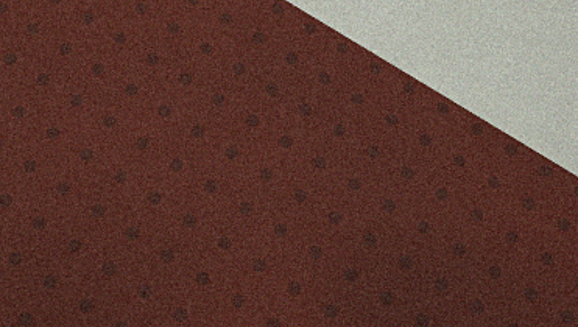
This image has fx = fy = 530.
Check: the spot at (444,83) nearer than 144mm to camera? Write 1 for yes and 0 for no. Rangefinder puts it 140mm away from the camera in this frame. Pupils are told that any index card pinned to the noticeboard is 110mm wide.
1

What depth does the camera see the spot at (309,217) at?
124mm

